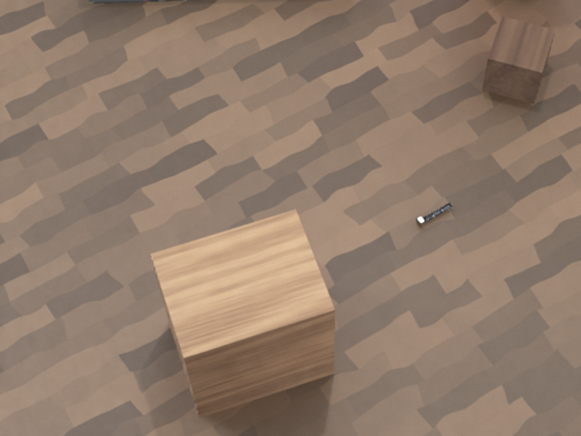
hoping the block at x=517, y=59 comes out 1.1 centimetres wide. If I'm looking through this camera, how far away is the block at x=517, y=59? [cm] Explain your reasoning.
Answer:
Real span ≈ 2.7 cm
Edges: (490, 52), (544, 67)
Span in the image = √((544 − 490)² + (67 − 52)²) = 56 px
Focal length ≈ 1270 px
Depth = focal length × real span ÷ span in the image = 1270 × 2.7 ÷ 56 = 61.2 cm
